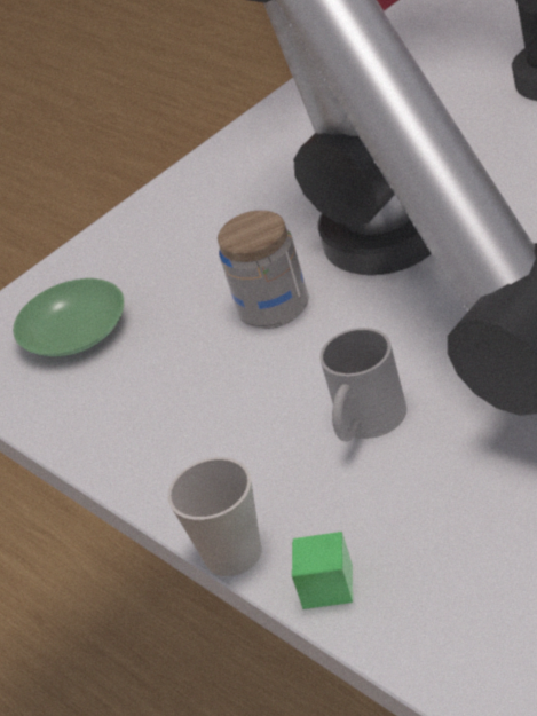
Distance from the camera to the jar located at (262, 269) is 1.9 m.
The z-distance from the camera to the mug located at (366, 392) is 1.7 m.
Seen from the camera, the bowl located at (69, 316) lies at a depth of 2.1 m.
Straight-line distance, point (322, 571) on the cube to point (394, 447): 0.2 m.
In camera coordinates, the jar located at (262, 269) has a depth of 1.9 m.
